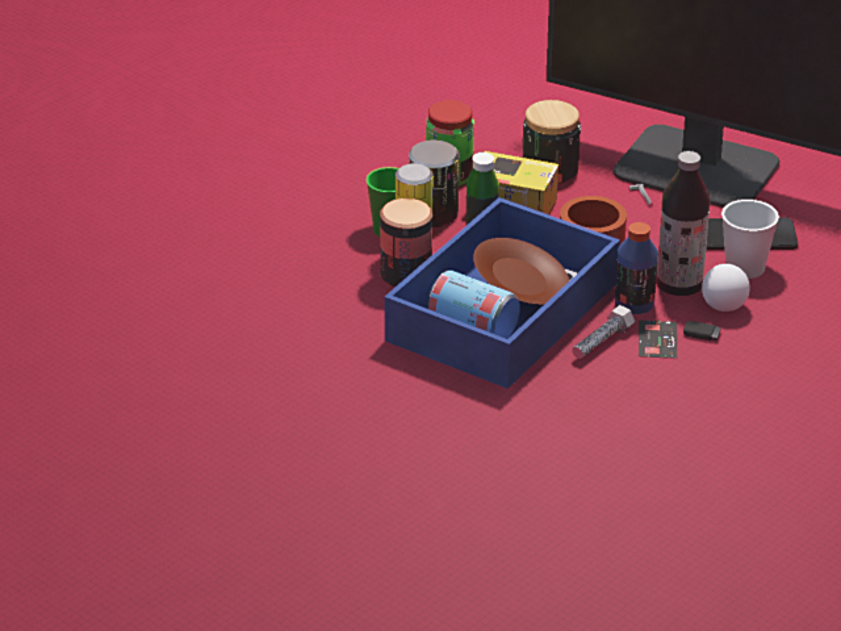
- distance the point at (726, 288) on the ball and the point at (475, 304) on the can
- 0.36 meters
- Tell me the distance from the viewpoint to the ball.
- 3.74 meters
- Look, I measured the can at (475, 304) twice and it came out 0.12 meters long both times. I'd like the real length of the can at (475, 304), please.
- 0.12 meters
